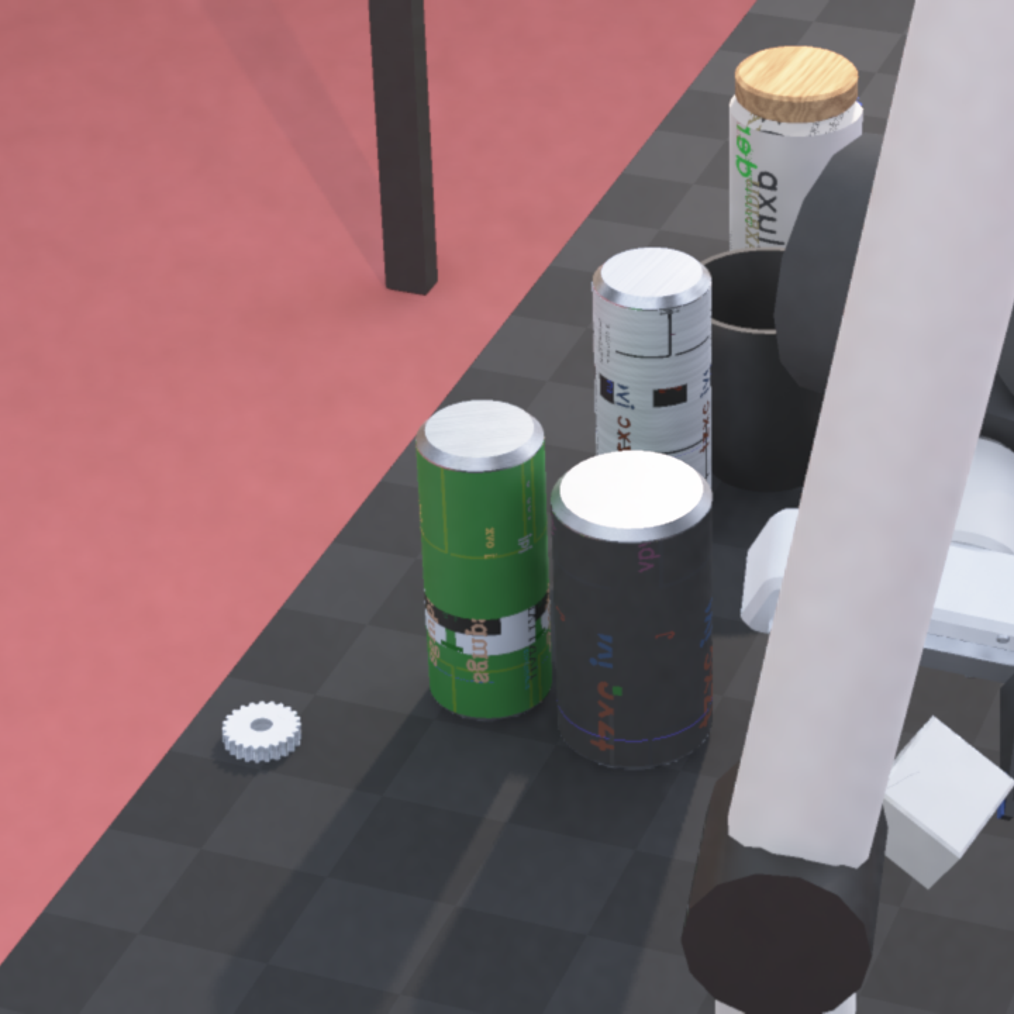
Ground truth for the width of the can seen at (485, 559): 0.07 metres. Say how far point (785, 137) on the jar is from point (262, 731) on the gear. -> 0.61 metres
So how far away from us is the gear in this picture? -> 1.93 metres
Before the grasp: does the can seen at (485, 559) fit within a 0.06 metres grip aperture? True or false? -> False
